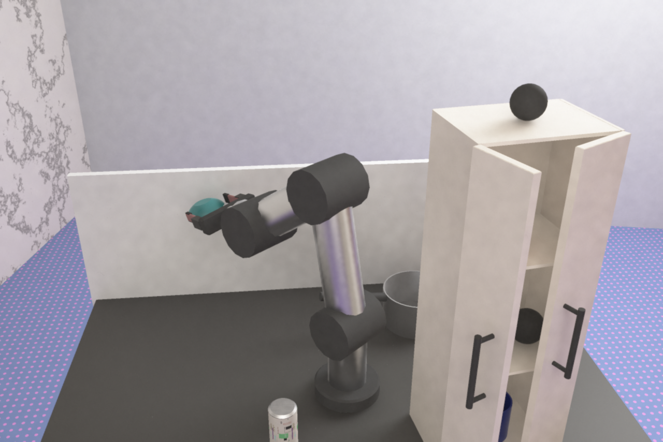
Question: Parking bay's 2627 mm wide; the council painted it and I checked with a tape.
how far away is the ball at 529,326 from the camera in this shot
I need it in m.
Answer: Around 1.162 metres

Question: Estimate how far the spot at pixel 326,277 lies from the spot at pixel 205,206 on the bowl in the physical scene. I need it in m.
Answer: Around 0.427 metres

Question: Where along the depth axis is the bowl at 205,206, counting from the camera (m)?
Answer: Around 1.536 metres

